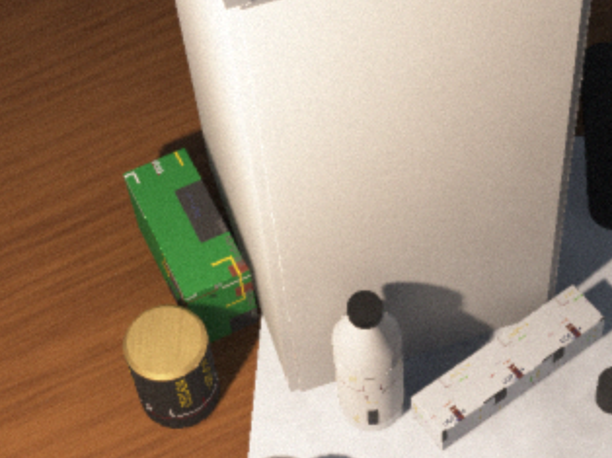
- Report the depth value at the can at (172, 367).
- about 1.5 metres
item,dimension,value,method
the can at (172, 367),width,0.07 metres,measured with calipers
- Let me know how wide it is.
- 0.07 metres
